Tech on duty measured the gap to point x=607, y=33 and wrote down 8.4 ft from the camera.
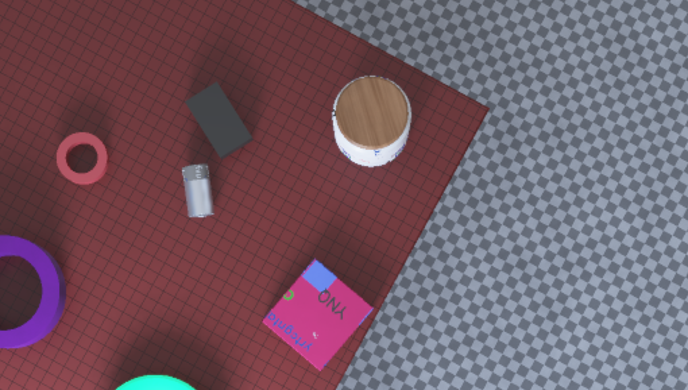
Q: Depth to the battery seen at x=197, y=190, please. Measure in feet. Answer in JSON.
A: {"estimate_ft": 6.5}
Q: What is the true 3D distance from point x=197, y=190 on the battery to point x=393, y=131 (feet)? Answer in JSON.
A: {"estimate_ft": 0.7}
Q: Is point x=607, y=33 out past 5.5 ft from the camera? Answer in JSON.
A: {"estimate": true}
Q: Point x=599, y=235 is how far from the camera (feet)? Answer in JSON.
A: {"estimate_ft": 8.3}
